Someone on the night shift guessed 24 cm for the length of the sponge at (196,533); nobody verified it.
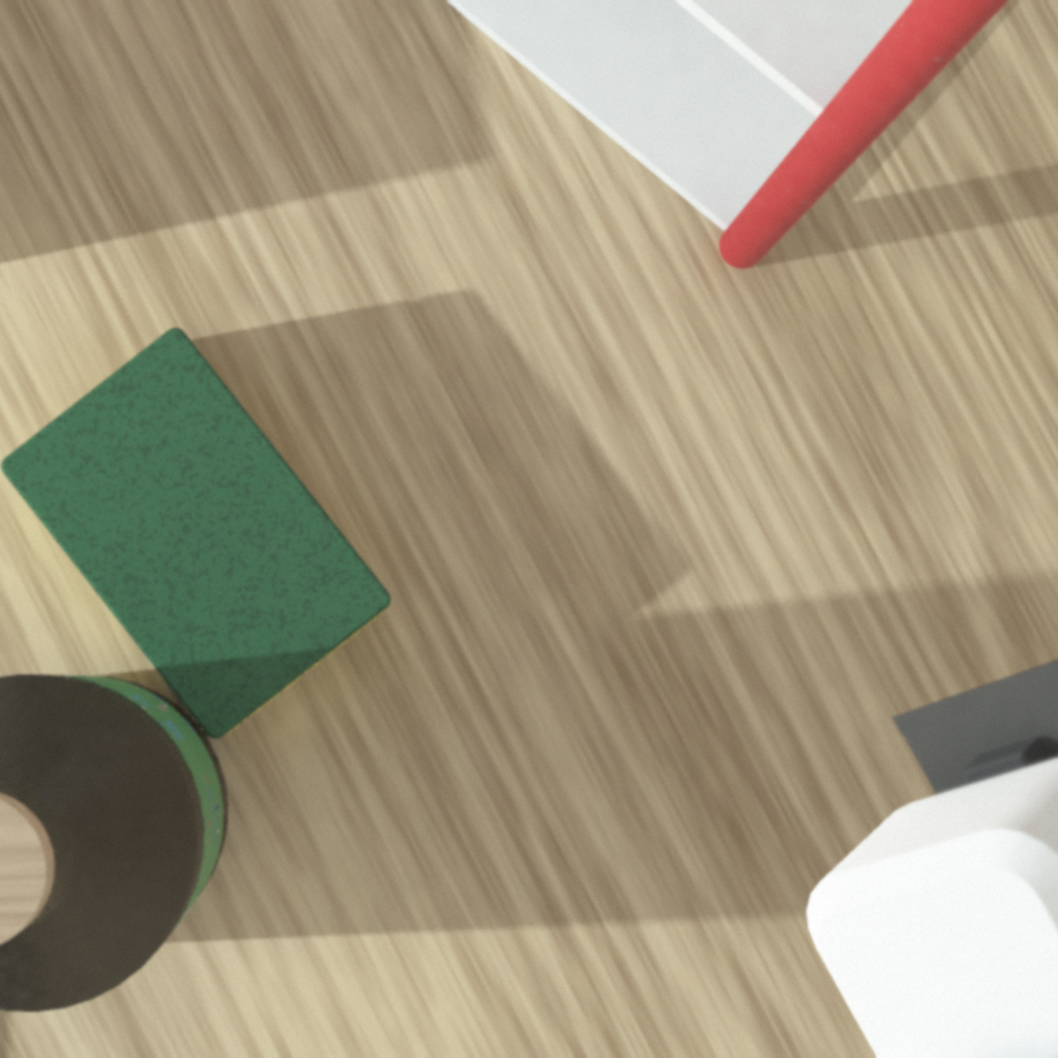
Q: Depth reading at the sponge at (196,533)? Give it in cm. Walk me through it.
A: Physical size ≈ 9.7 cm
Edge pixels: (86, 393), (305, 673)
Size in the image = √((305 − 86)² + (673 − 393)²) = 355 px
Focal length ≈ 3250 px
Depth = focal length × physical size / size in the image = 3250 × 9.7 / 355 = 88.8 cm
